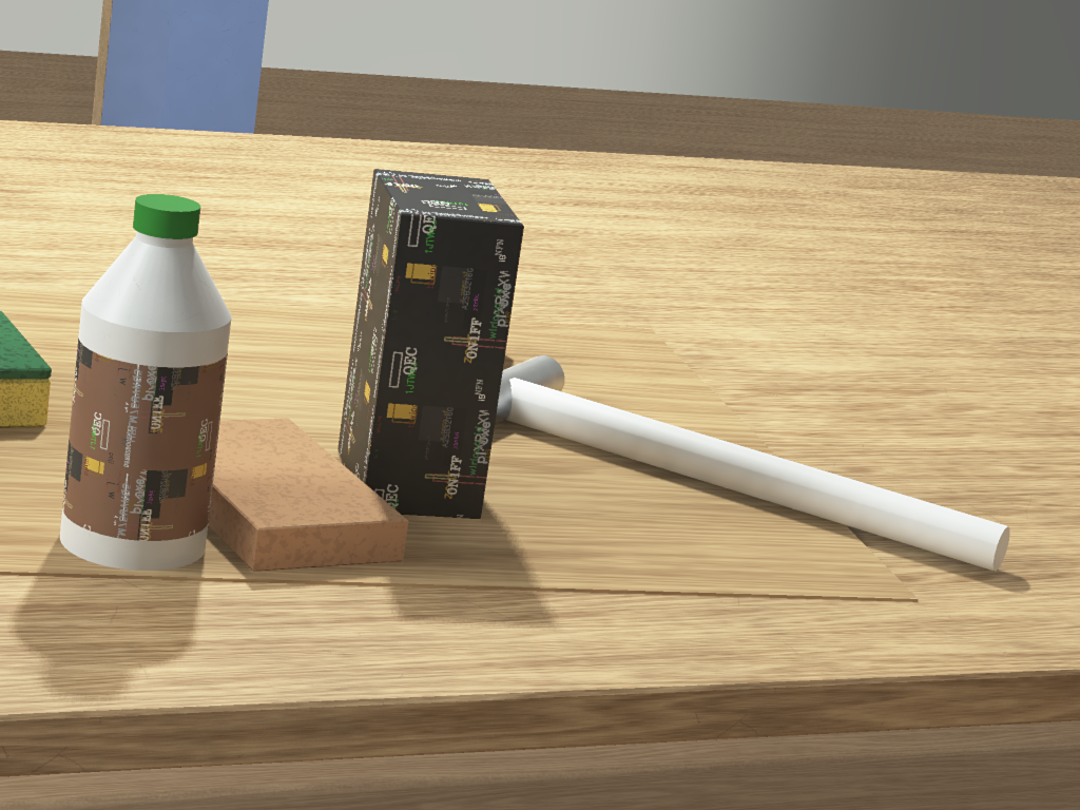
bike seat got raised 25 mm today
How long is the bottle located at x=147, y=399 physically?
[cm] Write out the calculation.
Distance ~ 117.0 cm
Opposite edges: (131, 568), (167, 195)
Size in the image = sqrt((167 - 131)**2 + (568 - 195)**2) = 375 px
Focal length ~ 2530 px
Actual size = distance * size in the image / focal length = 117.0 * 375 / 2530 = 17.3 cm
